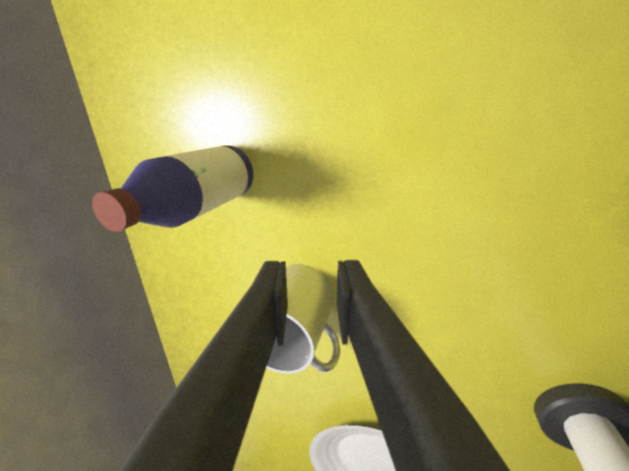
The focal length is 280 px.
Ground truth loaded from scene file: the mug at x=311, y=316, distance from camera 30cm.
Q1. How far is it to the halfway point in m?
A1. 0.15 meters

